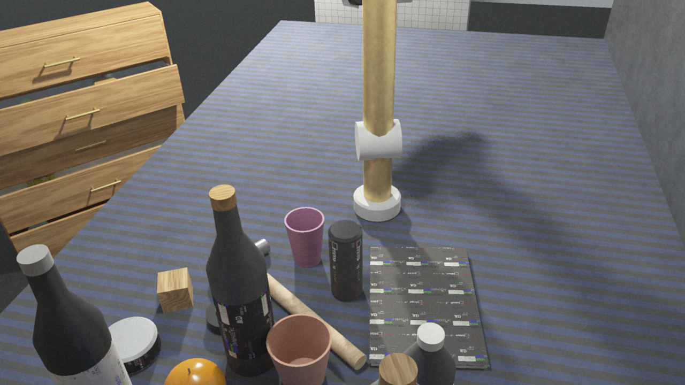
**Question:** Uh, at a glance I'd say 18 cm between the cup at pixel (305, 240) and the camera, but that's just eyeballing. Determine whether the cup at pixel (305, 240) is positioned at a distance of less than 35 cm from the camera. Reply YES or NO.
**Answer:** NO

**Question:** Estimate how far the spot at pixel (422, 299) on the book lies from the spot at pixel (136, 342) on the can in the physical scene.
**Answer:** 44 cm

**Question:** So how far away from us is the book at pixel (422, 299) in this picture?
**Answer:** 89 cm

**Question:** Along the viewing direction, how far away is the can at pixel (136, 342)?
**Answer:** 80 cm

